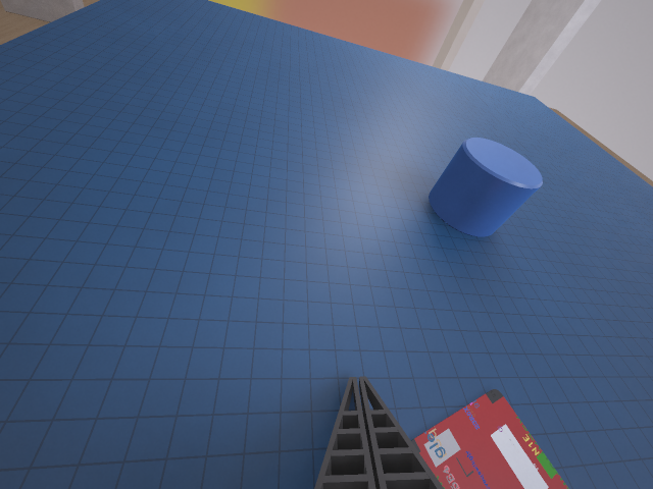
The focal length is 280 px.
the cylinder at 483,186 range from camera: 6.8 in
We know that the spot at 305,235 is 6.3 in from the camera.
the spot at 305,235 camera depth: 6.3 in
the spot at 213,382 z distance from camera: 4 in
